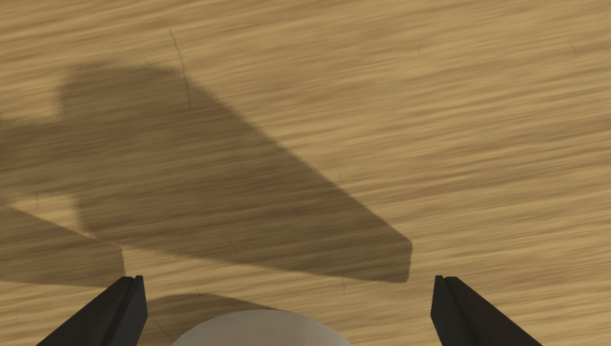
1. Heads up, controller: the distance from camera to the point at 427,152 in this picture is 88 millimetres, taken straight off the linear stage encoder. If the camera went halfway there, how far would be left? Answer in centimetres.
4.4 cm
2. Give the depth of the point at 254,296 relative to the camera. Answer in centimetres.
approximately 9.9 cm
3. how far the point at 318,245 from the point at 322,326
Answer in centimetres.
approximately 1.9 cm
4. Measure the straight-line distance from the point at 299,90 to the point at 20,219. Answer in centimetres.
approximately 5.7 cm
